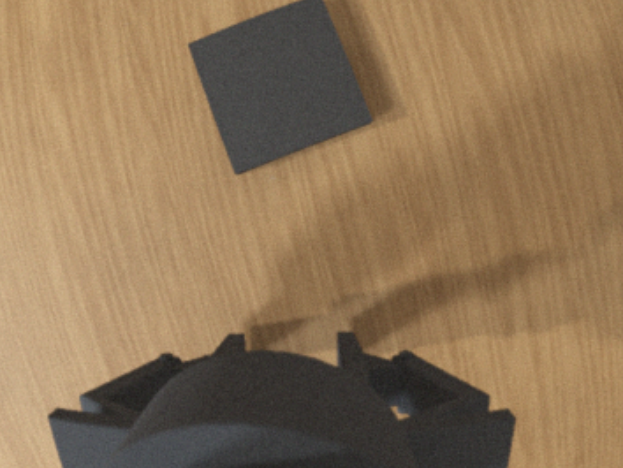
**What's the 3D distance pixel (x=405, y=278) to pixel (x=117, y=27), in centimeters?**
From pixel (x=405, y=278) to pixel (x=117, y=27) it is 15.4cm.

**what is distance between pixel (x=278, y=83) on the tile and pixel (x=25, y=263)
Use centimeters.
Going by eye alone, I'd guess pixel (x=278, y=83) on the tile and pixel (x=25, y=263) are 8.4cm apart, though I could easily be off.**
From pixel (x=278, y=83) on the tile to pixel (x=25, y=263) it is 13.2cm.

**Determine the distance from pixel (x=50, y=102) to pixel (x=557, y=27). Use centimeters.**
The segment joining pixel (x=50, y=102) and pixel (x=557, y=27) has a length of 21.7cm.

